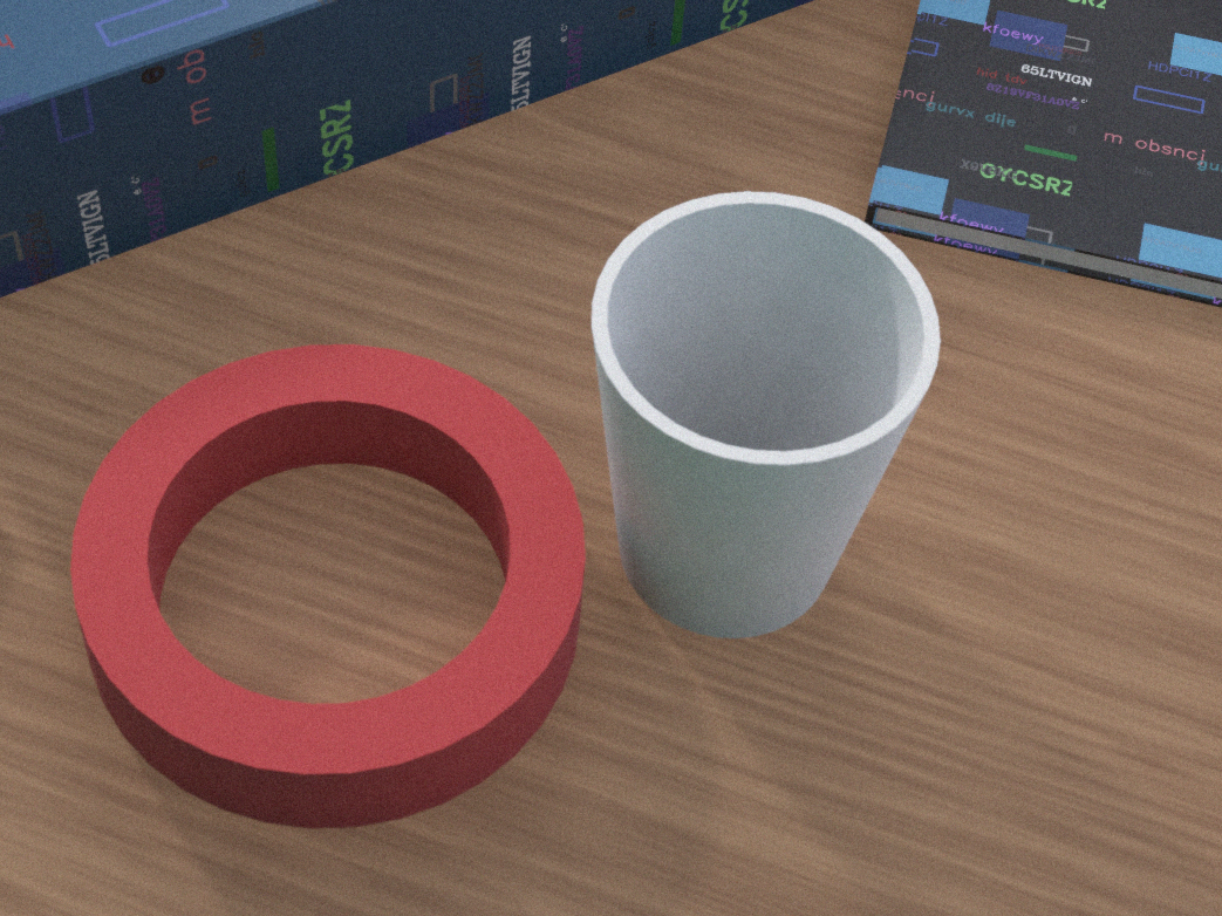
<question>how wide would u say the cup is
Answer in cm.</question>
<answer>approx. 6.3 centimeters</answer>
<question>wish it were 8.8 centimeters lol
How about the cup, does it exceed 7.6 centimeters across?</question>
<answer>nope</answer>
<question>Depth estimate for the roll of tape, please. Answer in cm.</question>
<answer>approx. 45.5 centimeters</answer>
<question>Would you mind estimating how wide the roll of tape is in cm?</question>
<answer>approx. 10.5 centimeters</answer>
